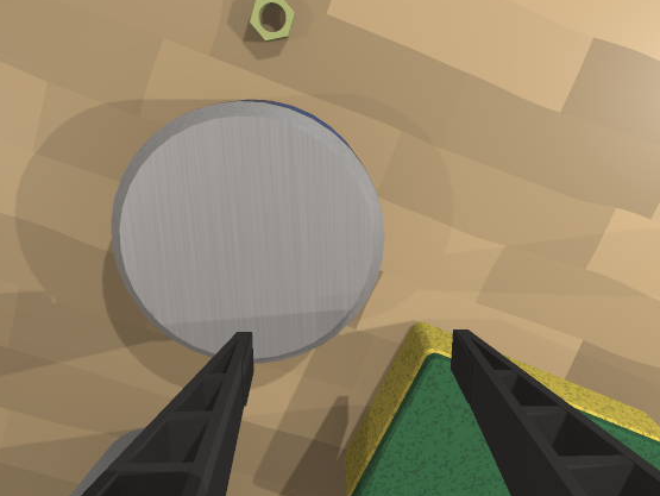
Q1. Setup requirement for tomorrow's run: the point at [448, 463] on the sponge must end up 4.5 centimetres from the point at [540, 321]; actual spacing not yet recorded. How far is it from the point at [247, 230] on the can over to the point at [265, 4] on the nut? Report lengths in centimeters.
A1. 7.3

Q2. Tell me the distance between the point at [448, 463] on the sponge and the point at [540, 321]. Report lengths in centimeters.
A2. 6.6

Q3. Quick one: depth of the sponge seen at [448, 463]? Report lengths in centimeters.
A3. 18.9

